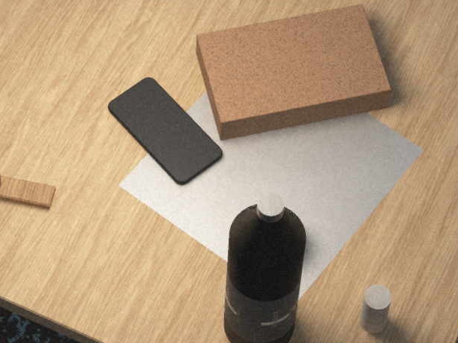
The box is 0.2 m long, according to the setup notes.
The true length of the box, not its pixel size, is 0.2 m.
